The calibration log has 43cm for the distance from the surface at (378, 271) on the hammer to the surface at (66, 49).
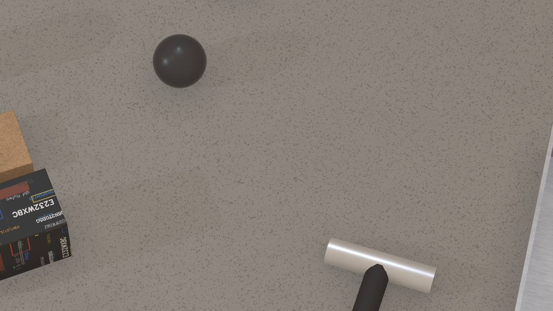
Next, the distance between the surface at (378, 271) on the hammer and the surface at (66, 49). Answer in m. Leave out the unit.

0.43

